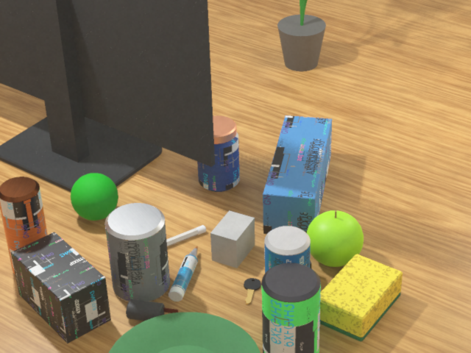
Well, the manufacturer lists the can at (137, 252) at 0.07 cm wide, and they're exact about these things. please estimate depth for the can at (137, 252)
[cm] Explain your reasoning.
0.07 cm can't be right, so I'll go by the picture.
Actual size ≈ 7.2 cm
Edge pixels: (109, 255), (167, 250)
Size in the image = √((167 - 109)² + (255 - 250)²) = 58 px
Focal length ≈ 1020 px
Distance from the camera = focal length · actual size / size in the image = 1020 · 7.2 / 58 = 126.6 cm
